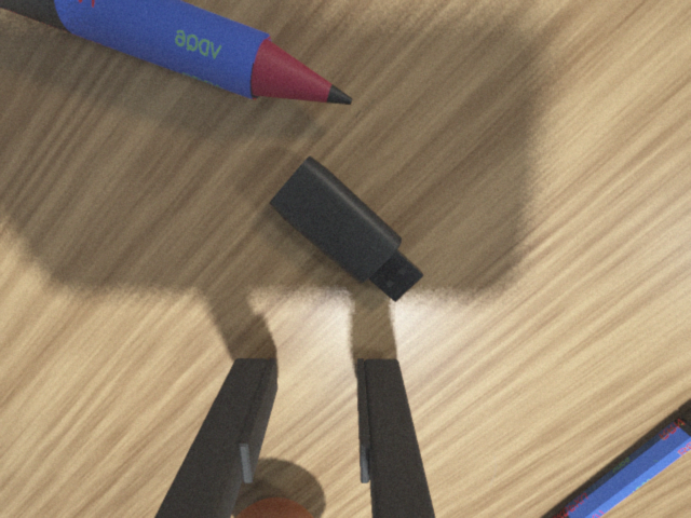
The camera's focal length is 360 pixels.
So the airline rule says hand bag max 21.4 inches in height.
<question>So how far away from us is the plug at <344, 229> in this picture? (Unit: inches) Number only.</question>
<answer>3.9</answer>
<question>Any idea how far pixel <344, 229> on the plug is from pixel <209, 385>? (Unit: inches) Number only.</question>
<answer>3</answer>
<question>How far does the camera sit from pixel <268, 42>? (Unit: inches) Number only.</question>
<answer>3.3</answer>
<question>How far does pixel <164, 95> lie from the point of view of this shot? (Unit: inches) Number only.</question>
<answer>3.8</answer>
